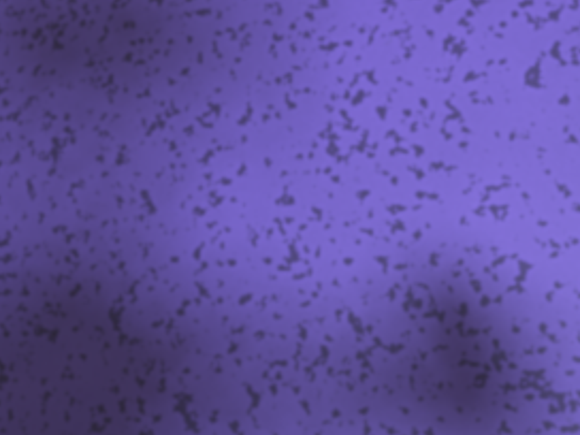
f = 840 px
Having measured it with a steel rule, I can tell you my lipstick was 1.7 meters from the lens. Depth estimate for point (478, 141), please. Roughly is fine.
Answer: roughly 0.19 meters
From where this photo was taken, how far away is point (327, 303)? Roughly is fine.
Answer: roughly 0.19 meters
